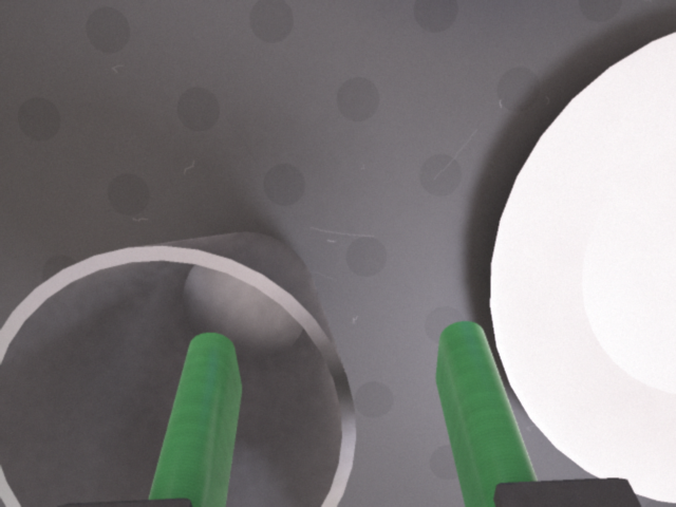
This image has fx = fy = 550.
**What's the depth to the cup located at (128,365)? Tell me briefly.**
Along the camera's viewing axis, the cup located at (128,365) is 7 inches out.

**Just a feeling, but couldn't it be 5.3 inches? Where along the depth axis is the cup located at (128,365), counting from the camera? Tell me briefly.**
Relative to the camera, the cup located at (128,365) sits at a depth of 7 inches.

